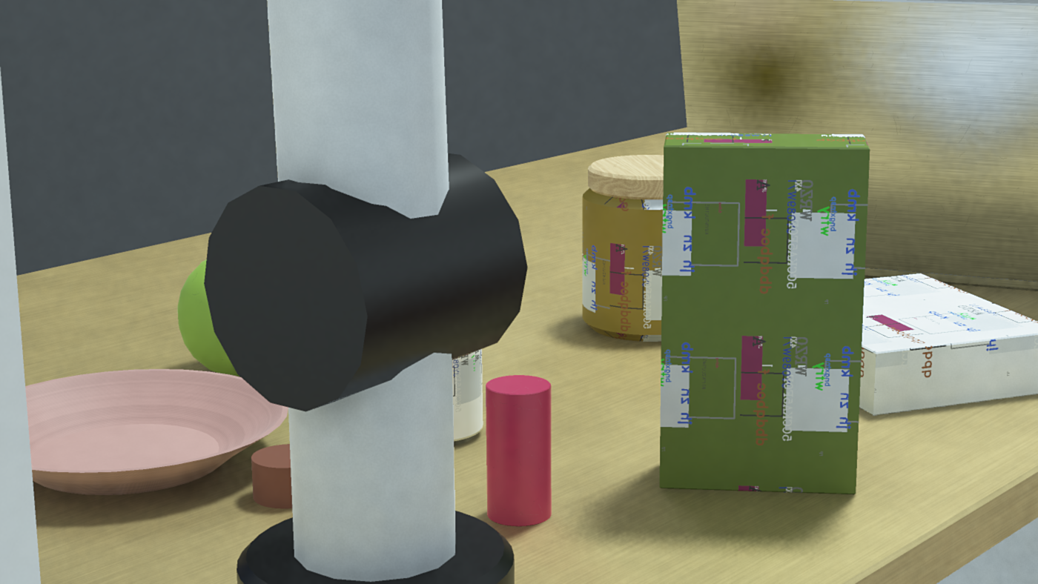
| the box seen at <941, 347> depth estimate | 102cm |
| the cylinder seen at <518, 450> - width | 3cm |
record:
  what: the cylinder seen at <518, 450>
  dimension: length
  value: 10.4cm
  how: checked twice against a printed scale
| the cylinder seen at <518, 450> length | 10.4cm |
